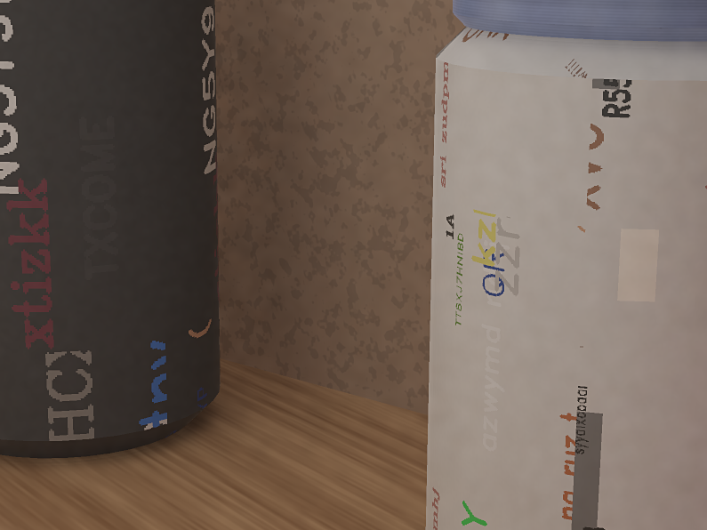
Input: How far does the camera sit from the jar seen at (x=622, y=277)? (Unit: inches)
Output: 8.1 inches.
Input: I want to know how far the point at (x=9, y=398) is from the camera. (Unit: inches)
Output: 11.7 inches.
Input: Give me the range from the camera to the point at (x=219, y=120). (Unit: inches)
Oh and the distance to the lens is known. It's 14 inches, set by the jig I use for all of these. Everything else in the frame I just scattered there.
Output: 14 inches.
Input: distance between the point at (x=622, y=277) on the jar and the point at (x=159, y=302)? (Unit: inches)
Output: 4.8 inches.
